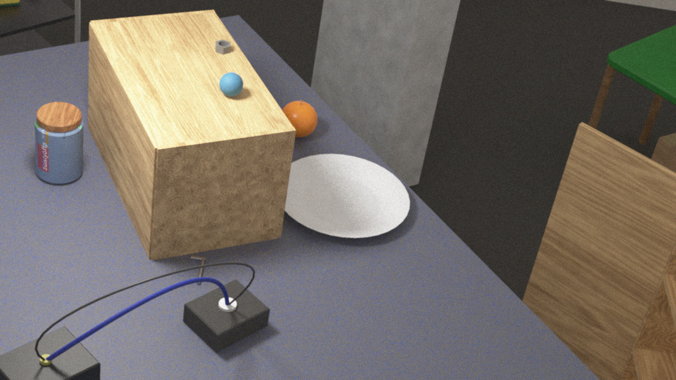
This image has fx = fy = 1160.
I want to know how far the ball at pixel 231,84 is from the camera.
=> approx. 1.9 metres
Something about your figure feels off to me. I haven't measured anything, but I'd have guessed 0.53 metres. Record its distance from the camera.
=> approx. 1.9 metres
